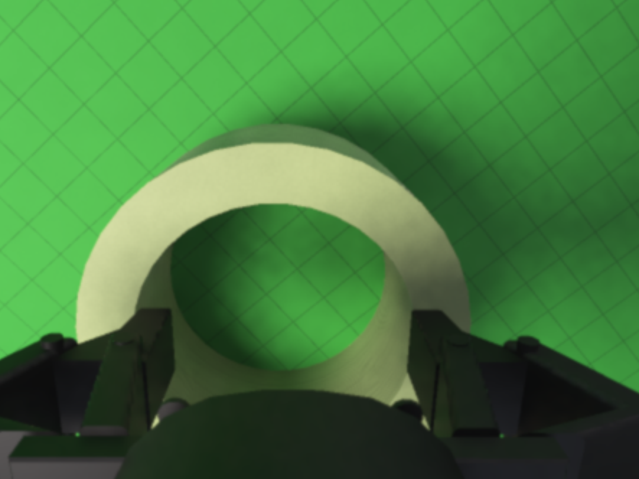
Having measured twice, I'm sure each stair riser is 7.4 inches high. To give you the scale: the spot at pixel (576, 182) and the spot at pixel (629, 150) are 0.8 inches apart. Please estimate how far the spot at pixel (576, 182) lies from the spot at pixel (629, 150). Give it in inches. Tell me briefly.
0.8 inches
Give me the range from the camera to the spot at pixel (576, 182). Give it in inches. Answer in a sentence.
It's 7.7 inches away.
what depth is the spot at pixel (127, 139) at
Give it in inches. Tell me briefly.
7.2 inches from the camera.
